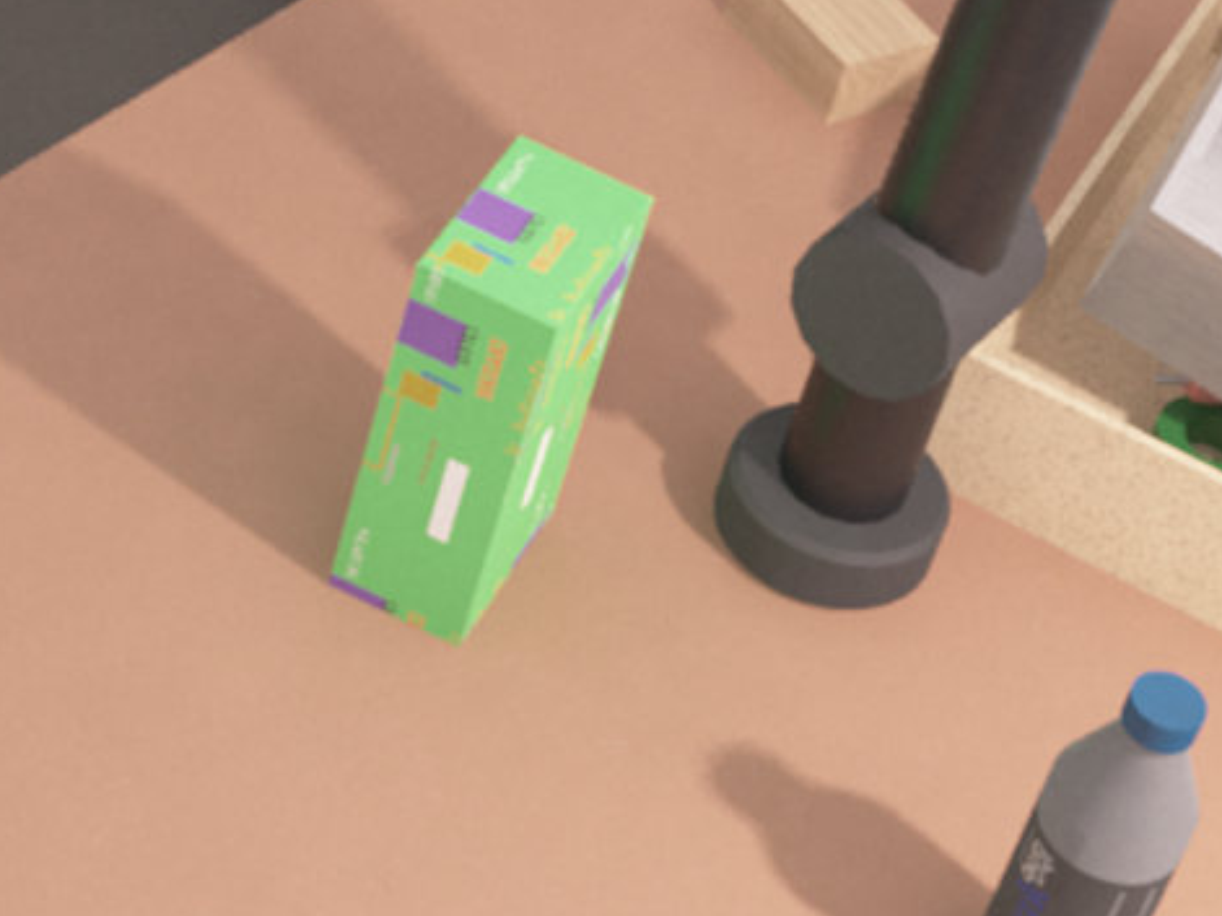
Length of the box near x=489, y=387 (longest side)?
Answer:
20 cm.
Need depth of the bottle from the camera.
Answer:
156 cm.
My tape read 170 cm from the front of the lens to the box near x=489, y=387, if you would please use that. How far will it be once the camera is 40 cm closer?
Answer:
130 cm.
